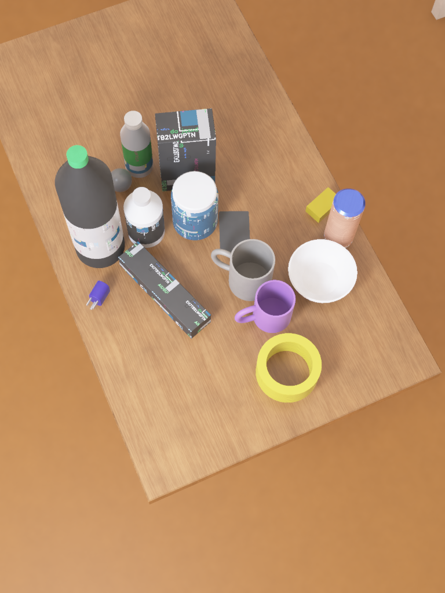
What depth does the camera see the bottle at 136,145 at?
roughly 1.53 metres

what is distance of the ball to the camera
roughly 1.58 metres

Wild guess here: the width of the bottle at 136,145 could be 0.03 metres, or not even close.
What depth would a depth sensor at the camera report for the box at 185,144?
roughly 1.48 metres

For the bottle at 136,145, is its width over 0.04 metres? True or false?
true

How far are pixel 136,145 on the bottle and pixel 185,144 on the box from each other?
roughly 0.1 metres

